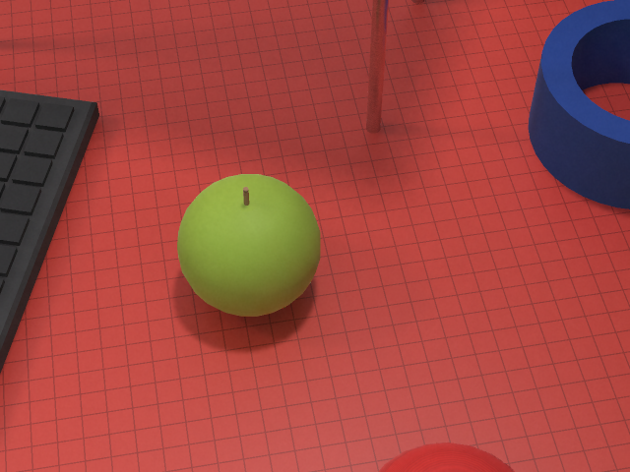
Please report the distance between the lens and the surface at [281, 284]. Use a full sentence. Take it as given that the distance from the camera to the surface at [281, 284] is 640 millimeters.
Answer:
Seen from the camera, the surface at [281, 284] lies at a depth of 640 millimeters.
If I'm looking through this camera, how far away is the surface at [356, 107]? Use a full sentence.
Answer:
Measured from the camera, the surface at [356, 107] is 780 millimeters away.
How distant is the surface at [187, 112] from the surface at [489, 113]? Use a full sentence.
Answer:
The Euclidean distance from the surface at [489, 113] to the surface at [187, 112] measures 192 millimeters.
